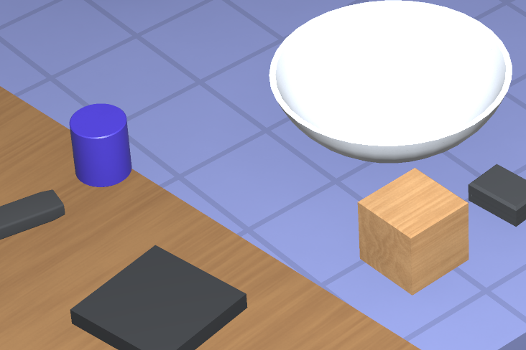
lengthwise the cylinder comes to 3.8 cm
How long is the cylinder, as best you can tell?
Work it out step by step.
True size = 3.8 cm (as stated)
So the length is 3.8 cm.
